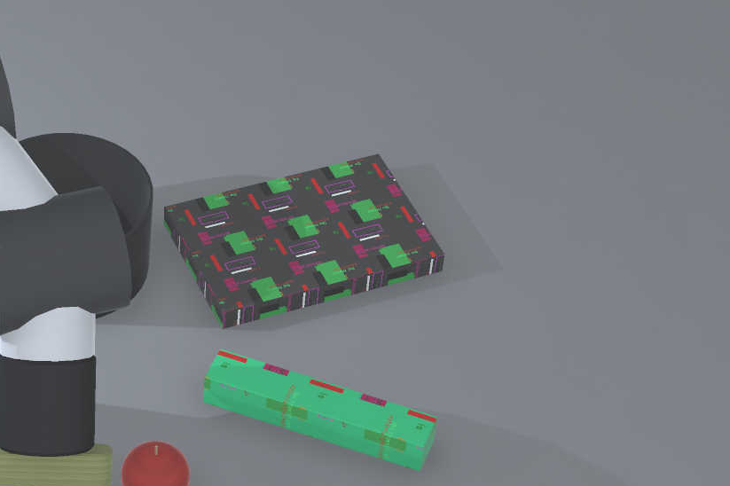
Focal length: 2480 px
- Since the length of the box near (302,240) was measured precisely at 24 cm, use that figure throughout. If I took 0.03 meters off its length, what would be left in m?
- 0.21 meters.
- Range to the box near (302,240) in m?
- ~2.45 meters.
